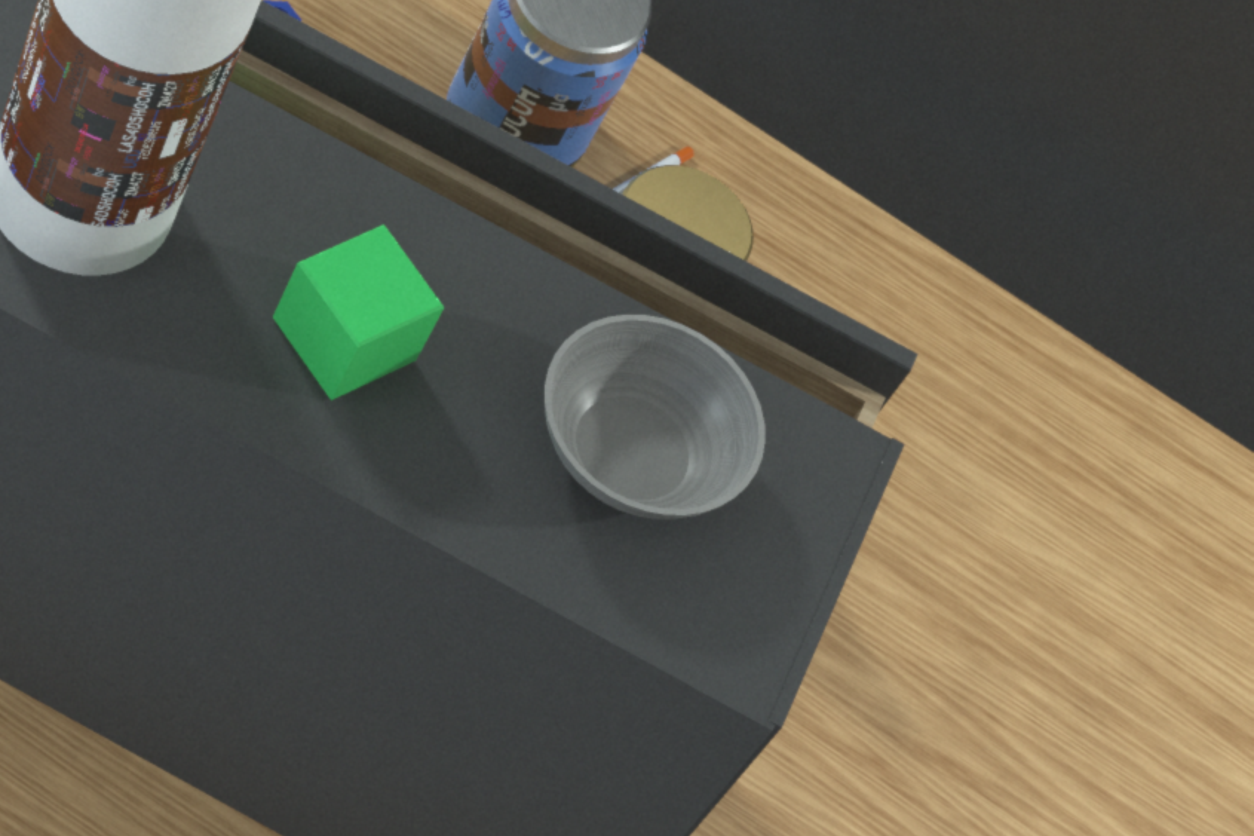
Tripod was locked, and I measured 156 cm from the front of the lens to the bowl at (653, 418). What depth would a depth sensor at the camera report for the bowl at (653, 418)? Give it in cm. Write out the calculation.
Distance from the camera ≈ 156.0 cm (as stated)
No estimate is needed, so the answer is 156.0 cm.
